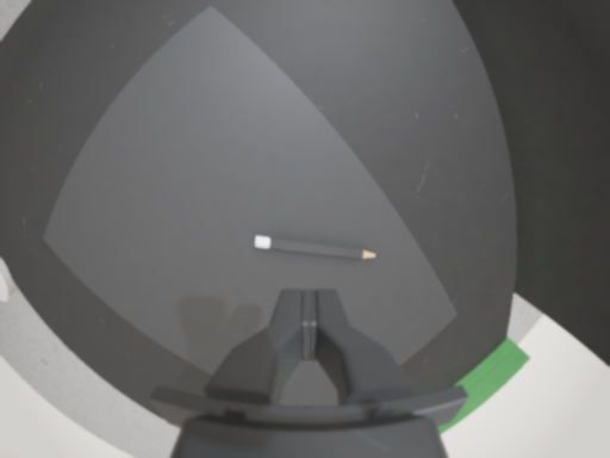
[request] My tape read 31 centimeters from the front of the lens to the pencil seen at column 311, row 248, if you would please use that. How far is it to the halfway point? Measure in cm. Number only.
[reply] 15.5
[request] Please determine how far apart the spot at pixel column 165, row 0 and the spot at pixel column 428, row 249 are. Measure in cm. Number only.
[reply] 54.8
